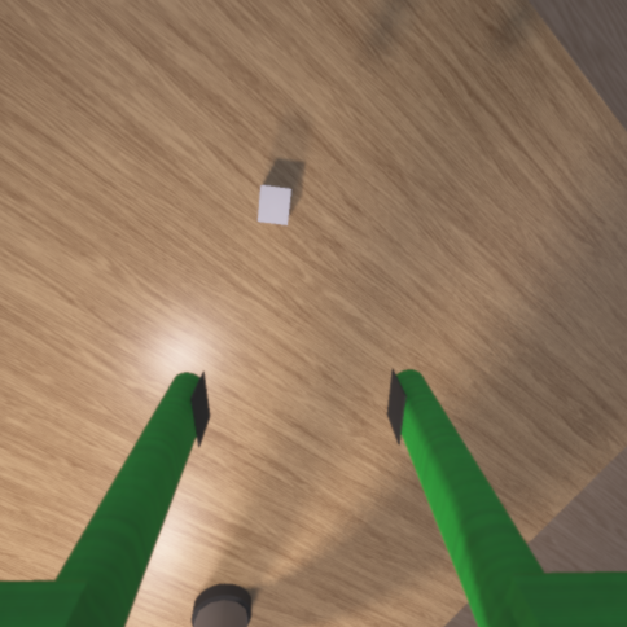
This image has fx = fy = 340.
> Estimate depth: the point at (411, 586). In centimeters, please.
58.2 cm.
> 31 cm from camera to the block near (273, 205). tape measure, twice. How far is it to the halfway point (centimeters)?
15.5 cm.
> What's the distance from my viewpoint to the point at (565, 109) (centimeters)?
37.5 cm.
